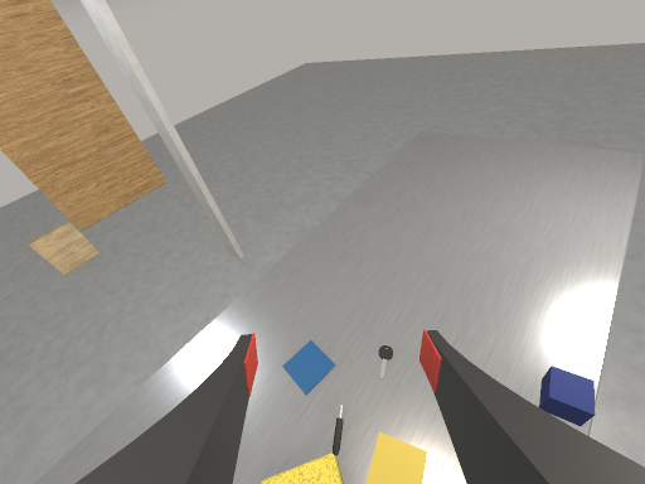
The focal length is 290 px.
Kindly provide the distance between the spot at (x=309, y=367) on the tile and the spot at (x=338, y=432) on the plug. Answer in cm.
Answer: 10.5 cm
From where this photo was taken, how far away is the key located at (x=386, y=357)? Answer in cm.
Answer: 45.2 cm
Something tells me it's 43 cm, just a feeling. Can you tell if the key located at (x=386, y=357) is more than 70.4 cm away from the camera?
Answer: Nope
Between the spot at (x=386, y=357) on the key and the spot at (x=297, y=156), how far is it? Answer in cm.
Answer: 230.2 cm
